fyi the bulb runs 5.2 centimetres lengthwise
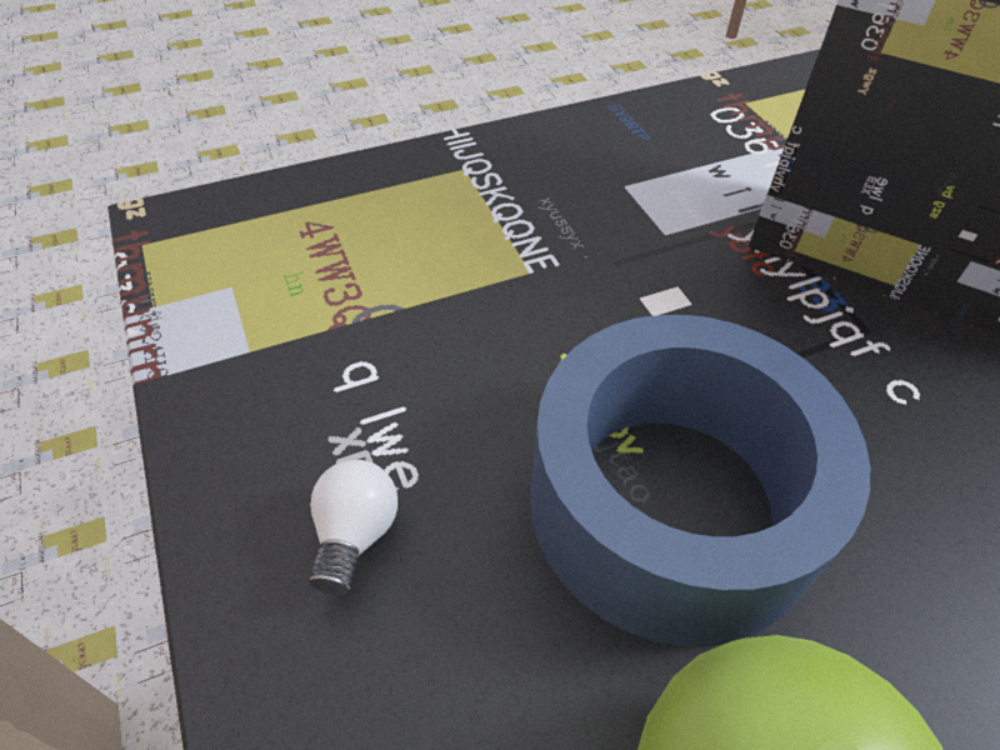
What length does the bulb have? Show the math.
True size = 5.2 cm, as given
No estimate is needed, so the answer is 5.2 cm.
